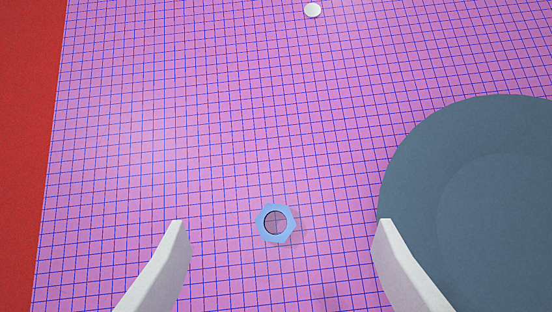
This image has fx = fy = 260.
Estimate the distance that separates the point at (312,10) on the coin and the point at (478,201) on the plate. About 26.1 cm
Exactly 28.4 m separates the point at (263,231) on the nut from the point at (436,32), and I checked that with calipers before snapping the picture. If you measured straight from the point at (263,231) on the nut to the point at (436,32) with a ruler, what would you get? Roughly 28.4 cm. The 28.4 m figure must have the wrong number or unit.
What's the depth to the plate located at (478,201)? About 23.8 cm
